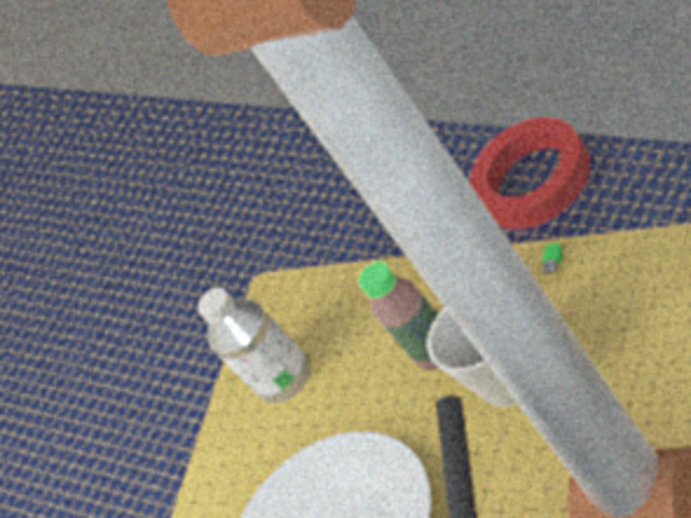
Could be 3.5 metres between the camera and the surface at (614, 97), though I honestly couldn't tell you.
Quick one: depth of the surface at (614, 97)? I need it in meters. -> 2.93 metres
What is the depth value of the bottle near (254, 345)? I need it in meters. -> 1.86 metres
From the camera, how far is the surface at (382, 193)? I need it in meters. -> 1.26 metres
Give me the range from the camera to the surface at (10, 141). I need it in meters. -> 2.41 metres
